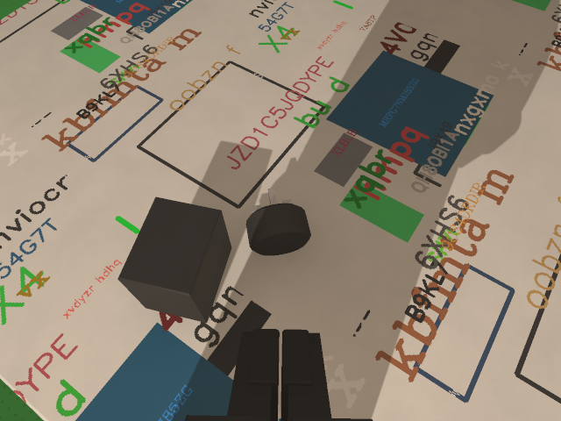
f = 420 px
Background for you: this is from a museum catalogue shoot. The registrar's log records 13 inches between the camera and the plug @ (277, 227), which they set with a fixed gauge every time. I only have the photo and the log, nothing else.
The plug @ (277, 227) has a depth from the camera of 13 inches.
